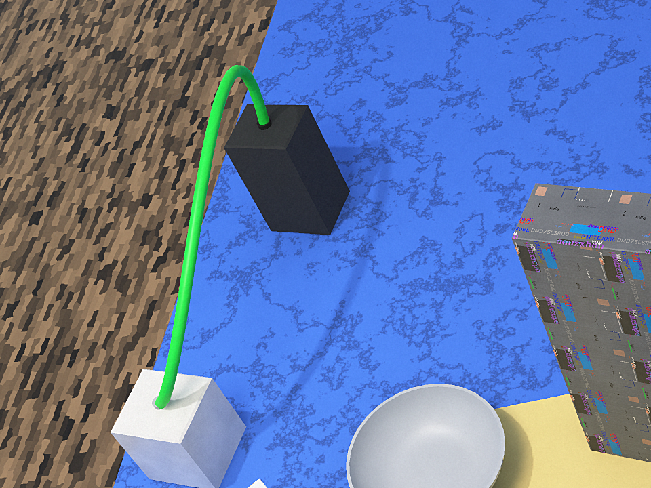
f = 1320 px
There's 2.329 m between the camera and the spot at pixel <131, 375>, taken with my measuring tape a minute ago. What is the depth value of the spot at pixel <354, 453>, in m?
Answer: 1.083 m
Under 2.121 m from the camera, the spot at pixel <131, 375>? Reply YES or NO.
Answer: NO
